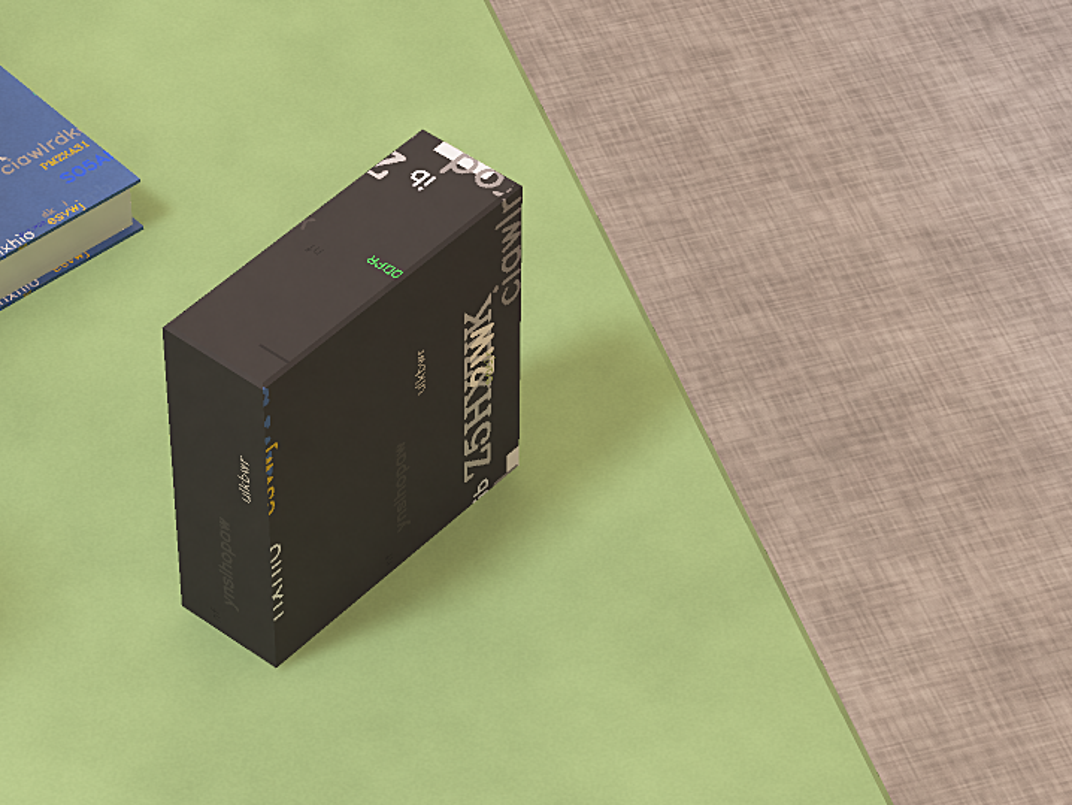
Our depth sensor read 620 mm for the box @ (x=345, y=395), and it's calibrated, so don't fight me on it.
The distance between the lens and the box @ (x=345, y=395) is 620 mm.
